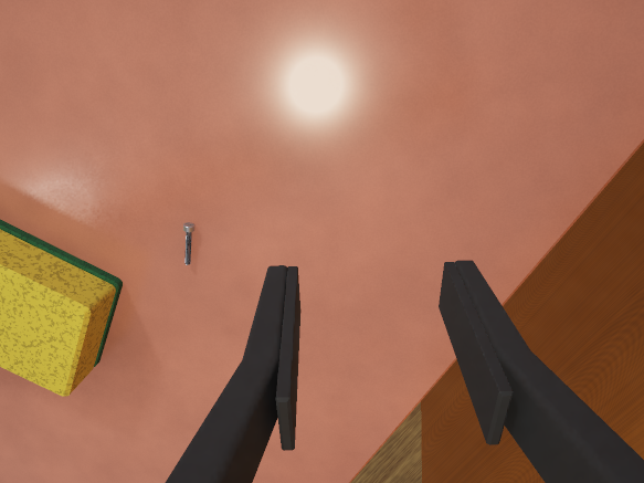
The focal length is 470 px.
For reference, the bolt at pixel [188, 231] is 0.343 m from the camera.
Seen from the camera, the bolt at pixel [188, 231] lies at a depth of 0.343 m.
